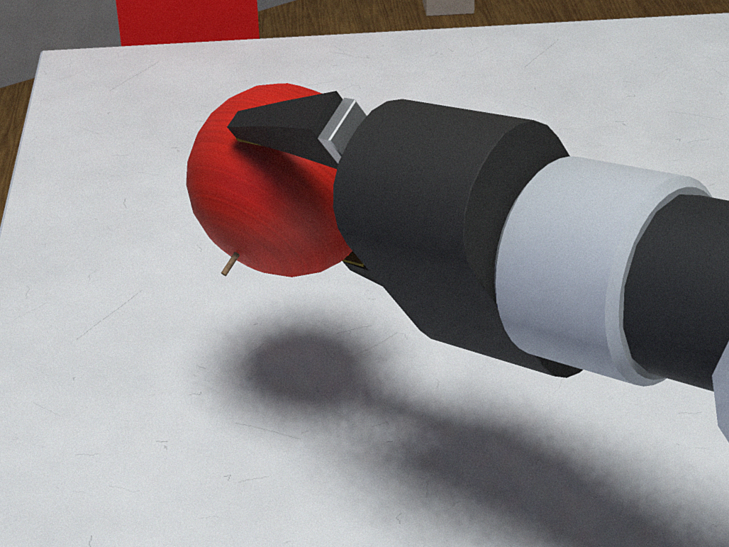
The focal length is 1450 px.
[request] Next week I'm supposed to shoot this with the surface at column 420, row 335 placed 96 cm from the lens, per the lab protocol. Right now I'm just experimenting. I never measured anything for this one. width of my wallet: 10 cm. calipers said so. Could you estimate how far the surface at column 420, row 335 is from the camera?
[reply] 71 cm.
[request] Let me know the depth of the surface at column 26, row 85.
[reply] 295 cm.
